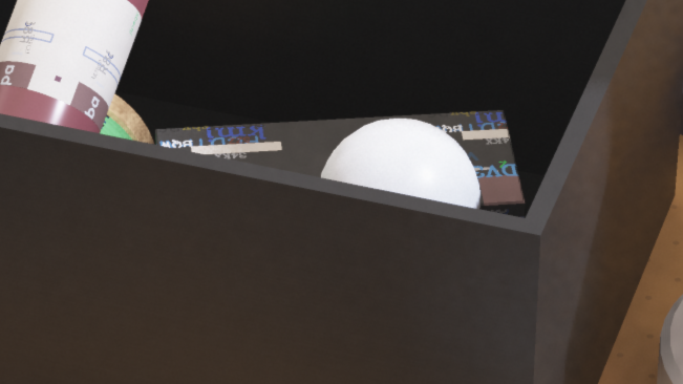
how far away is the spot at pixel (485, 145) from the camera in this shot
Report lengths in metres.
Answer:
1.46m
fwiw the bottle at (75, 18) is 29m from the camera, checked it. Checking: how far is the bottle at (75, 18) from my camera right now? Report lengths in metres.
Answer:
I think there's been a mix-up: it looks like 1.43m, not 29m.
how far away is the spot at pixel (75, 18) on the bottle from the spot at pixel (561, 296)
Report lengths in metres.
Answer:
0.24m
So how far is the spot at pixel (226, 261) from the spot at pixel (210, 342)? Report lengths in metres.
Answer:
0.04m
